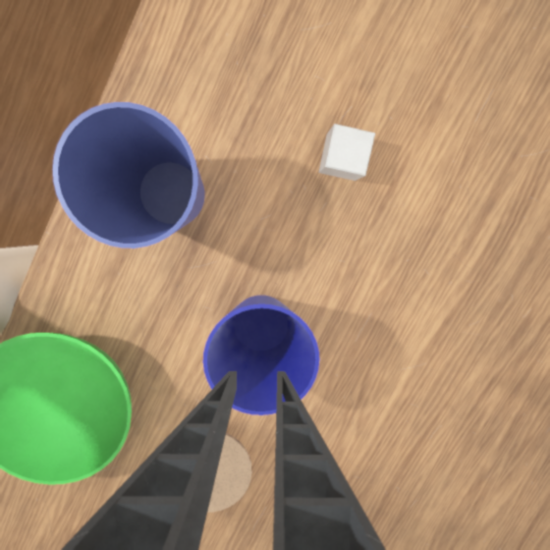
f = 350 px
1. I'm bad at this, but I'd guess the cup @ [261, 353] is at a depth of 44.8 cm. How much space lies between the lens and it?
34.5 cm
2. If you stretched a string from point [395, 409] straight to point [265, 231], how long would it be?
23.3 cm
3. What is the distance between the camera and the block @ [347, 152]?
29.5 cm
